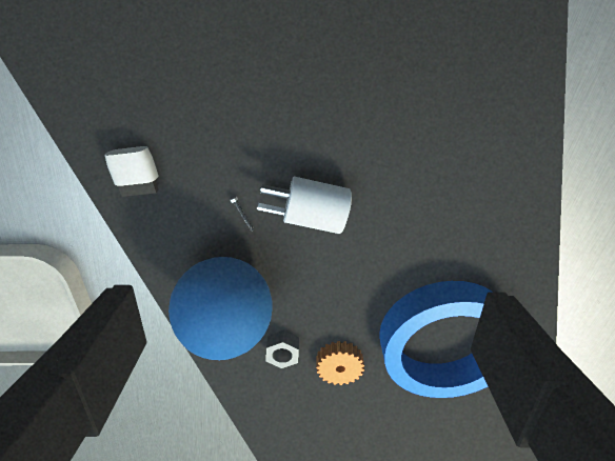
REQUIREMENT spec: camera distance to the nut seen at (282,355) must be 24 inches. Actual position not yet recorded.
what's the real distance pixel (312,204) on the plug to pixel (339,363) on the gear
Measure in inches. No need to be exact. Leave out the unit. 6
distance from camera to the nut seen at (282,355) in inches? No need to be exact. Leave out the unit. 12
